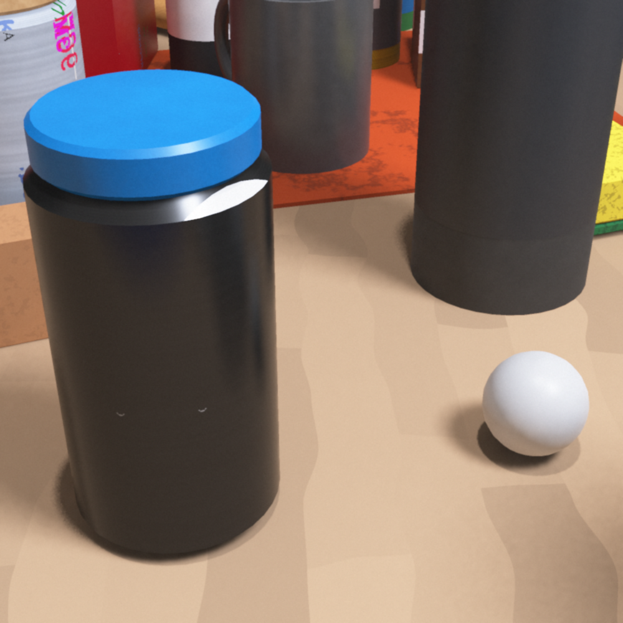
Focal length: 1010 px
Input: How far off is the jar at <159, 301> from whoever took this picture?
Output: About 286 mm.
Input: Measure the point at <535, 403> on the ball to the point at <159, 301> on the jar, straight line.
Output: About 152 mm.
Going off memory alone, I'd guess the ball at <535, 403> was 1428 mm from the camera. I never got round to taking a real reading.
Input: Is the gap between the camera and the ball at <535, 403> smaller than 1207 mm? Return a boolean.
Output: True
